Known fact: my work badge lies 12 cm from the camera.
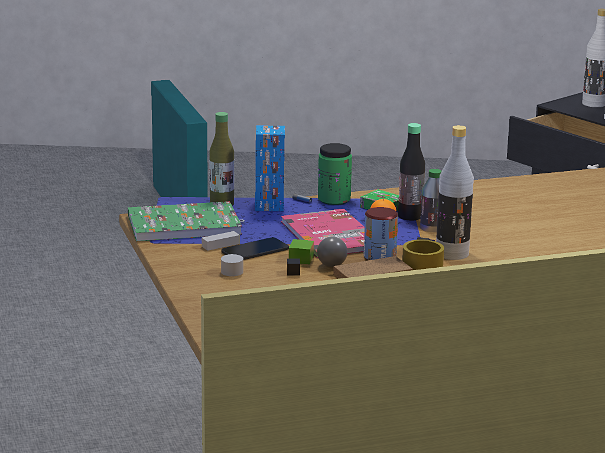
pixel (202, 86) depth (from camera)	647 cm.
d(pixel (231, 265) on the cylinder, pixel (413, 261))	40 cm.
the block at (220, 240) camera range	343 cm.
